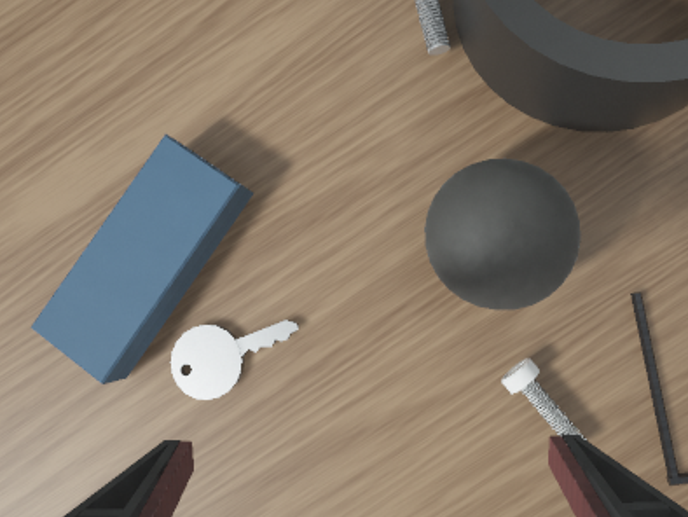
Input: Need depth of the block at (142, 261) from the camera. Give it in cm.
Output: 20.2 cm
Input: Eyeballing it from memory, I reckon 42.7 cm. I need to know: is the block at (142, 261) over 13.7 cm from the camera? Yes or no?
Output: Yes
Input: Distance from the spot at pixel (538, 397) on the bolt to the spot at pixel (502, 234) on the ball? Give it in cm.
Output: 6 cm
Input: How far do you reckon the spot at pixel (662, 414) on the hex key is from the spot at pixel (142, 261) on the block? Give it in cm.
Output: 16.8 cm
